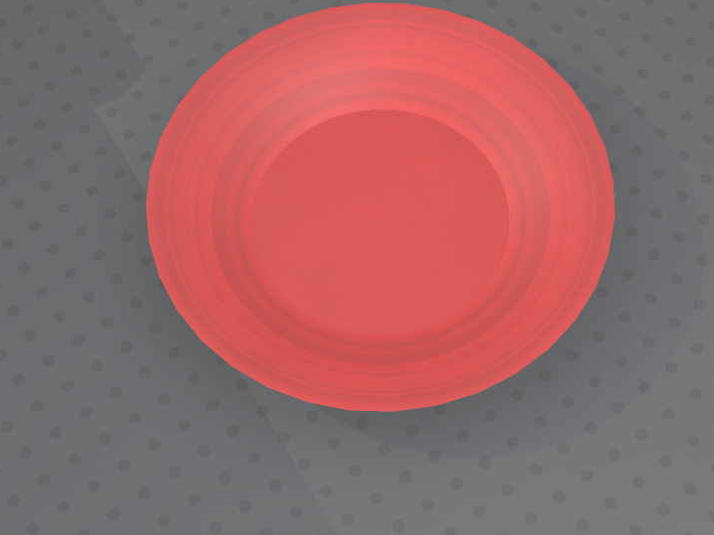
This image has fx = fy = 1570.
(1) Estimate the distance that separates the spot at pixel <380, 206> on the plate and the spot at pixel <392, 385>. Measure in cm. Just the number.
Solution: 8.3
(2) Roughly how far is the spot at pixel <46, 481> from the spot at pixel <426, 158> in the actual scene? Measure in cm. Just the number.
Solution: 19.5
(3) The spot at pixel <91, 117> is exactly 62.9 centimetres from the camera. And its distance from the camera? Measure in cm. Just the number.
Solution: 62.9
